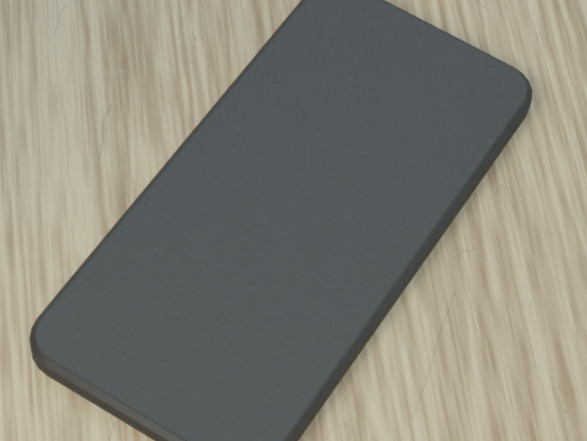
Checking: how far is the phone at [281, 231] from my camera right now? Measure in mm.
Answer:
535
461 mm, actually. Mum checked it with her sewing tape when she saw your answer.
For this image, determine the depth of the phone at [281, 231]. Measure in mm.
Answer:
461
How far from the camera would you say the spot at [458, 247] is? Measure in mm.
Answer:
470
